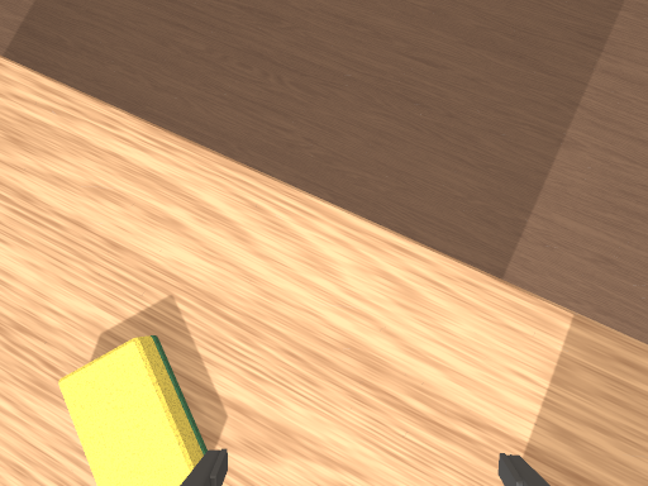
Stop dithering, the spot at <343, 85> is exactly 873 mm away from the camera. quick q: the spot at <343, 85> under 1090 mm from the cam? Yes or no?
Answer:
yes
